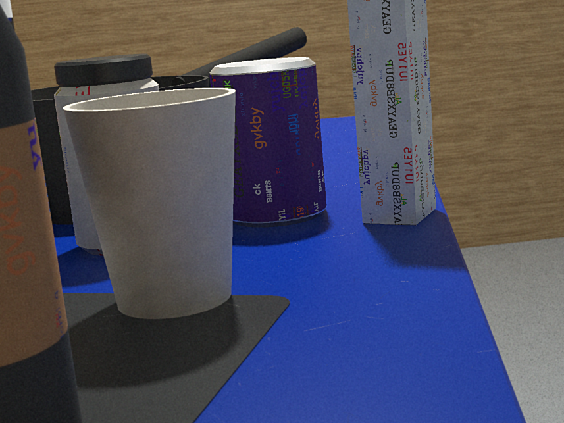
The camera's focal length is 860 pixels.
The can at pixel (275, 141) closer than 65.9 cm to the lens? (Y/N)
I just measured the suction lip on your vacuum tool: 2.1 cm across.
Y.
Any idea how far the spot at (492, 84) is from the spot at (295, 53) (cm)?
About 72.3 cm.
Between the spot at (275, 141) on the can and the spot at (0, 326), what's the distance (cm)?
About 32.1 cm.
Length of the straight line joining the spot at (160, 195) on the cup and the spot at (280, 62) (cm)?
About 20.5 cm.
